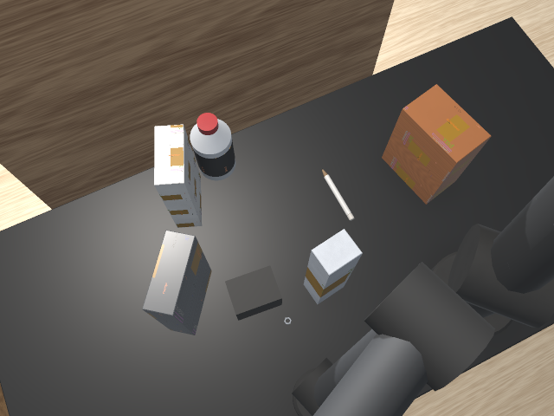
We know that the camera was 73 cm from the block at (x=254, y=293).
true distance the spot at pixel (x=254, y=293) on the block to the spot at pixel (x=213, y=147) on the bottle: 22 cm.
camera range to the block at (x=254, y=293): 73 cm.
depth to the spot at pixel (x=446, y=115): 71.8 cm.
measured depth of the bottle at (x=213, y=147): 75.6 cm.
